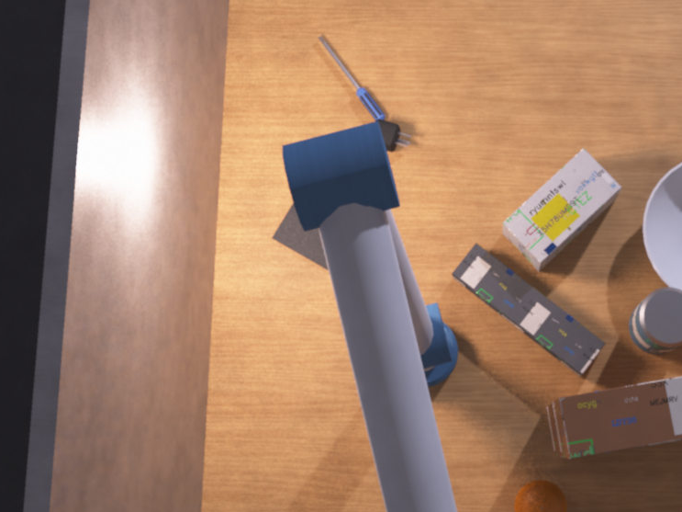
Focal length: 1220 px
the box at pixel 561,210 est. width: 0.07 metres.
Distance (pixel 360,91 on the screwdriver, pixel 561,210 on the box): 0.3 metres.
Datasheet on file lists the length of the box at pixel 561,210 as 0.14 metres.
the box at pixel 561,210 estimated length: 0.14 metres.
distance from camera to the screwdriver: 1.53 metres.
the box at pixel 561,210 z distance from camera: 1.44 metres.
